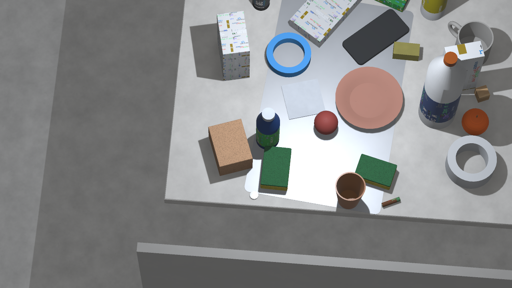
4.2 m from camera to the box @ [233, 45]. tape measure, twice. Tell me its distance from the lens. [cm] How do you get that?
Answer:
Depth ≈ 420.0 cm (given)
So the depth is 420.0 cm.
